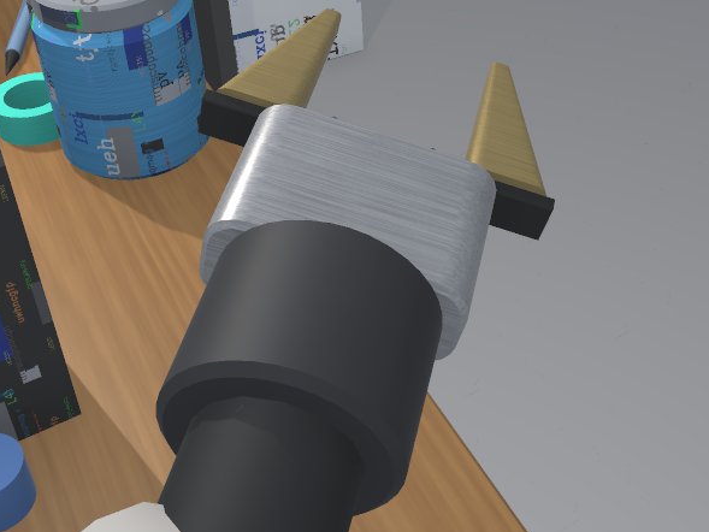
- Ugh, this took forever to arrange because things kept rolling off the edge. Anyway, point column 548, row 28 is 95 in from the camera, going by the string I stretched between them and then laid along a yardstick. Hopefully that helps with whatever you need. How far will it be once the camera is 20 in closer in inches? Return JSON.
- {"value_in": 75}
